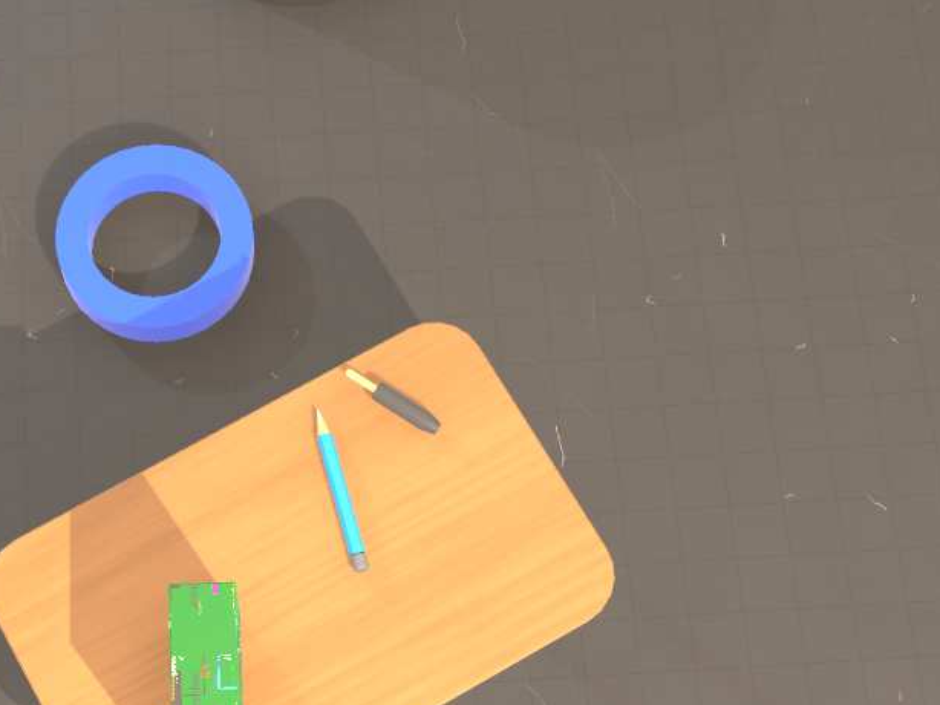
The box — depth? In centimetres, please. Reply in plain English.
The depth of the box is 85.6 cm.
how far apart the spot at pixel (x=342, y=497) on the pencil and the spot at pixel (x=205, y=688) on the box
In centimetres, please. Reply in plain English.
In the real scene, the spot at pixel (x=342, y=497) on the pencil and the spot at pixel (x=205, y=688) on the box are separated by 14.4 cm, point to point.
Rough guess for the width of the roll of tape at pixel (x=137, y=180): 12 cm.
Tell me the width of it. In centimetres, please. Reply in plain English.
Measured across, the roll of tape at pixel (x=137, y=180) comes to 11.2 cm.
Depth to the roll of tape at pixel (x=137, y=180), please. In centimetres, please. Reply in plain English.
The depth of the roll of tape at pixel (x=137, y=180) is 112.6 cm.
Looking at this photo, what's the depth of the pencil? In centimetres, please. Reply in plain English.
The pencil is at a depth of 96 cm.
